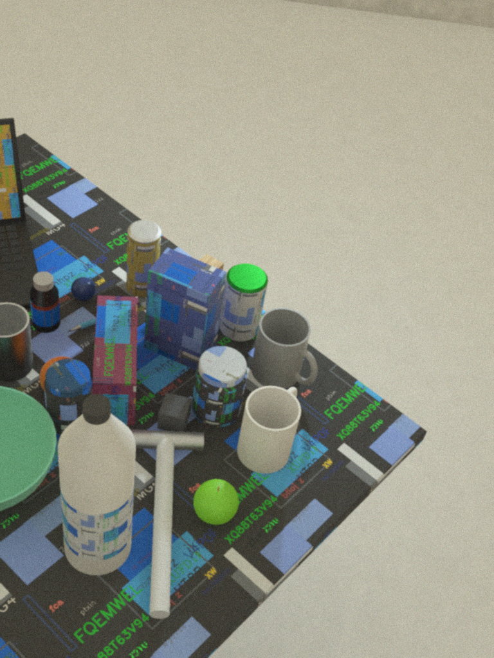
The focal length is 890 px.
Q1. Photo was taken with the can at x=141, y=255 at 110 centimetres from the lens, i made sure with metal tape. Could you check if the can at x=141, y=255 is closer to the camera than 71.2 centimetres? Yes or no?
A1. No

